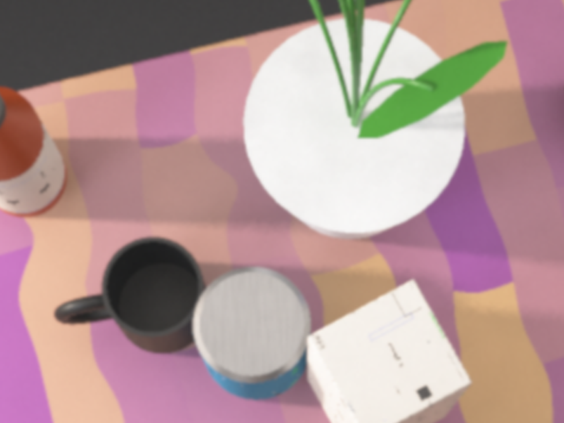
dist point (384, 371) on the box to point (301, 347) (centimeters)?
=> ~11.2 cm.
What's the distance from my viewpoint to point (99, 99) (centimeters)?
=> ~124.2 cm.
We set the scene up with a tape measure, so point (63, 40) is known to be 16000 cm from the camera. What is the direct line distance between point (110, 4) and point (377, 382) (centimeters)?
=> ~56.4 cm.
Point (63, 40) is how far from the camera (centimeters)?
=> Roughly 150.4 cm. The 16000 cm figure must have the wrong number or unit.
